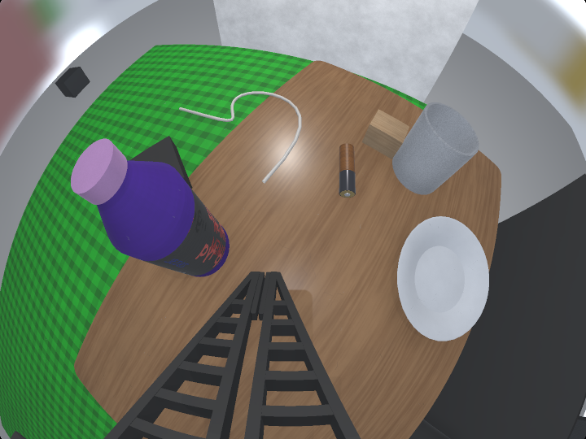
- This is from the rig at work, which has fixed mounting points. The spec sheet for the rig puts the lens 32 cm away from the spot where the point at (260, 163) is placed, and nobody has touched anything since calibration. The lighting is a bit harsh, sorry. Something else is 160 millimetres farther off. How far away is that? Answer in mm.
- That would be 480 millimetres.
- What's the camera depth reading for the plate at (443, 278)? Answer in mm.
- 264 millimetres.
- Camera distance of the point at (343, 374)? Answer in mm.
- 227 millimetres.
